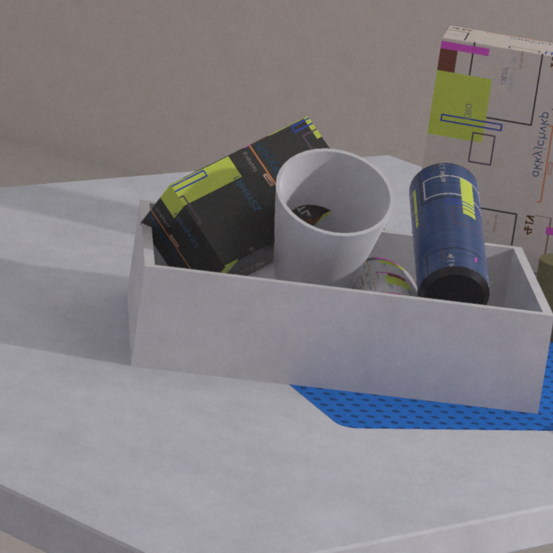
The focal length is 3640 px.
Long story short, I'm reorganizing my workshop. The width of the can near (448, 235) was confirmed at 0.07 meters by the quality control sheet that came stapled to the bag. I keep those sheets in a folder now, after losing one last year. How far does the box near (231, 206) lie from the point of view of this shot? 3.58 meters
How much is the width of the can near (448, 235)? 0.07 meters
